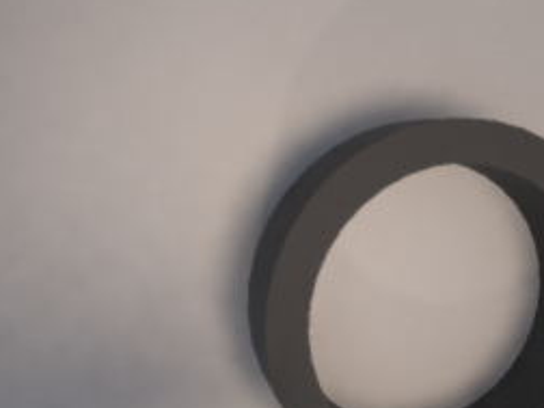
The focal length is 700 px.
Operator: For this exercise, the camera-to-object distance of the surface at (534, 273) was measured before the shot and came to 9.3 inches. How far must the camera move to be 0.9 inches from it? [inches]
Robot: 8.4 inches.
